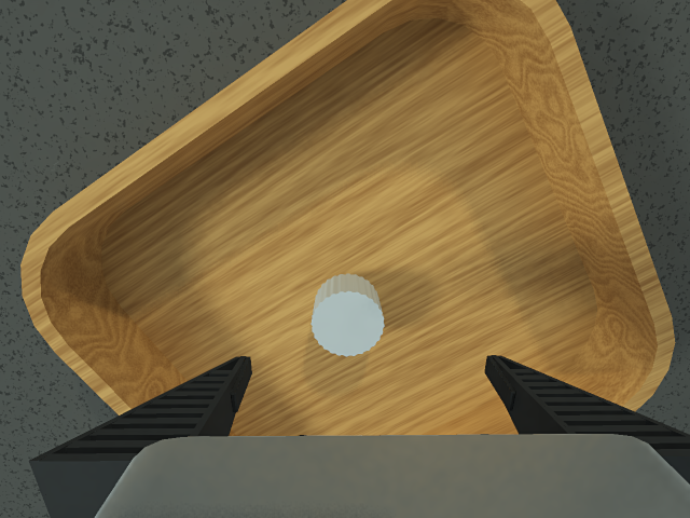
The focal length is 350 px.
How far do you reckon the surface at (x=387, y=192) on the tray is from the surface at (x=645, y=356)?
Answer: 14 centimeters.
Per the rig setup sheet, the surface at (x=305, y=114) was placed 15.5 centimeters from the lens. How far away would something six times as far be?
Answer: 93 centimeters.
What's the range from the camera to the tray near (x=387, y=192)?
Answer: 16.6 centimeters.
